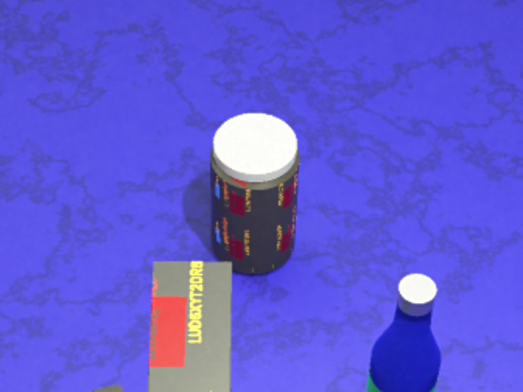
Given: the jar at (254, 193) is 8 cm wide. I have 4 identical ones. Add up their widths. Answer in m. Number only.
0.32

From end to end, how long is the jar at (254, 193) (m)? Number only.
0.16

